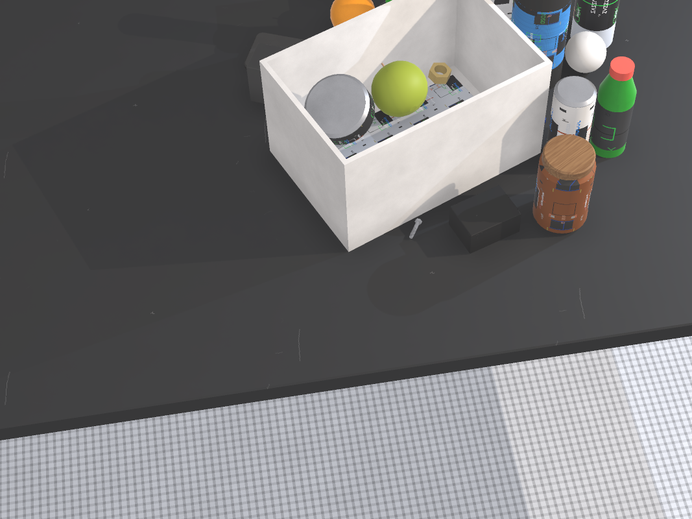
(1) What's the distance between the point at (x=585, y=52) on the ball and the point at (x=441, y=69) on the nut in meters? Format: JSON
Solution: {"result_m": 0.21}
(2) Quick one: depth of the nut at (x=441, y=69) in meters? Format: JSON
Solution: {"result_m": 1.75}
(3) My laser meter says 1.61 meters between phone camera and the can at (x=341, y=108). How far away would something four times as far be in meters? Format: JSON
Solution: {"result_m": 6.44}
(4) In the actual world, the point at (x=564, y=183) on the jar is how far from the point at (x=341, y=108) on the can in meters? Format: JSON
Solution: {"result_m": 0.28}
